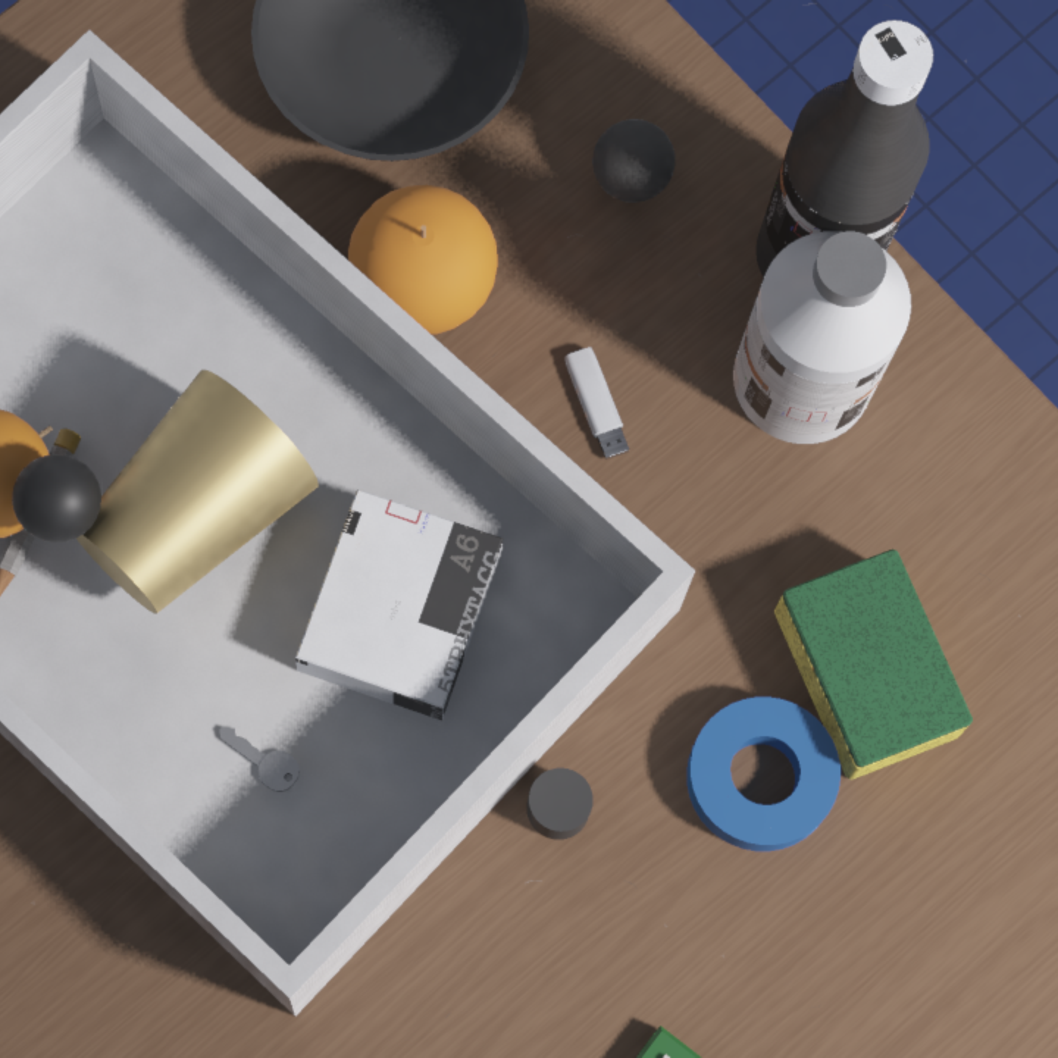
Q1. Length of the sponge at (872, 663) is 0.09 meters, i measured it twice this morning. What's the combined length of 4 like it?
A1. 0.36 meters

